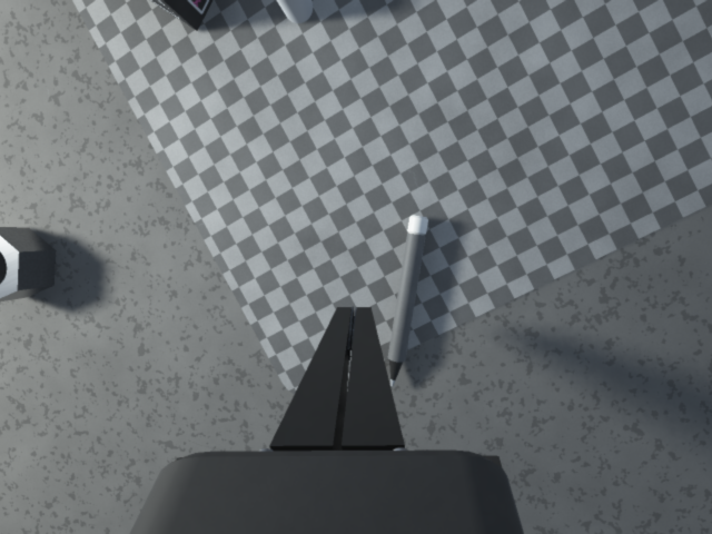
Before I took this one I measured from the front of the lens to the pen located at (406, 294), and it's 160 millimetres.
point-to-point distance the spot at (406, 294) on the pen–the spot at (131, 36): 185 millimetres
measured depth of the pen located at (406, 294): 160 millimetres
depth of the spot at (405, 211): 165 millimetres
